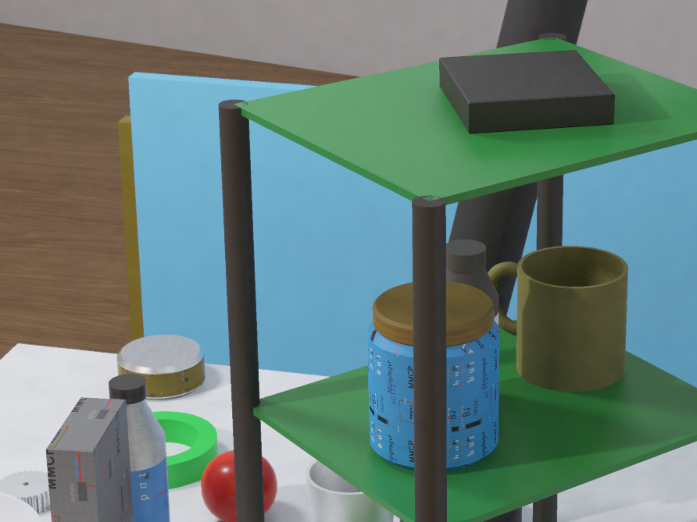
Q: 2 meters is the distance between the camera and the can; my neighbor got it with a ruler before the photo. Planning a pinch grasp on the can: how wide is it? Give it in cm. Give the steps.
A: Depth ≈ 200.0 cm (given)
Edges: (117, 369), (204, 365)
Apparent span = sqrt((204 - 117)^2 + (369 - 365)^2) = 87 px
Focal length ≈ 2030 px
Actual span = depth * apparent span / focal length = 200.0 * 87 / 2030 = 8.6 cm
